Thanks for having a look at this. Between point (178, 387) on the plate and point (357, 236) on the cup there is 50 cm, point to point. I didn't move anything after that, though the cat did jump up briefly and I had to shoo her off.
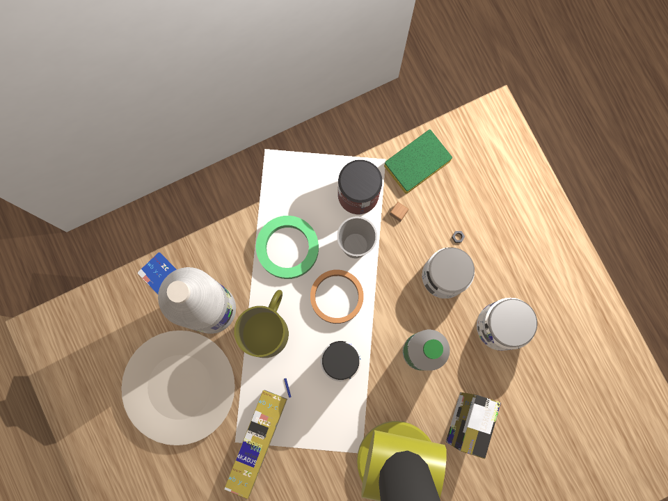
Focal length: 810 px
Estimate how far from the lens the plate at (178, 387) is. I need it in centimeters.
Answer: 171
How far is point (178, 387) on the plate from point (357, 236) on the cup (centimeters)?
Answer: 50
